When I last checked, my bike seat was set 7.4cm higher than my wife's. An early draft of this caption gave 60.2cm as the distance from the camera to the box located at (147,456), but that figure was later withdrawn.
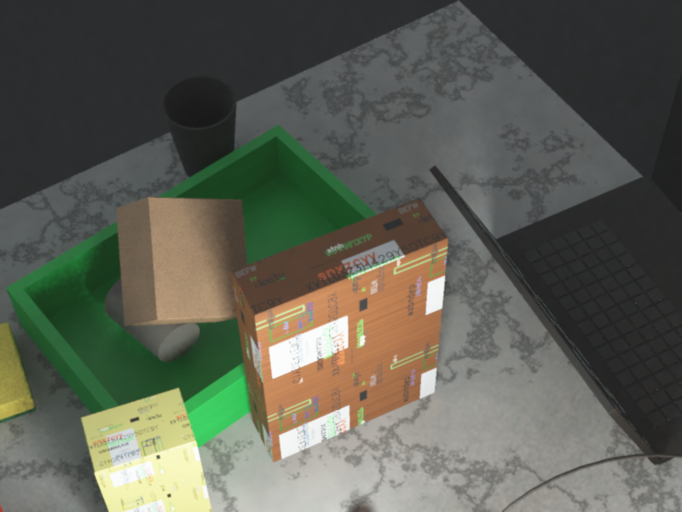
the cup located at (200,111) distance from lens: 151.9cm
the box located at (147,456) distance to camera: 111.2cm
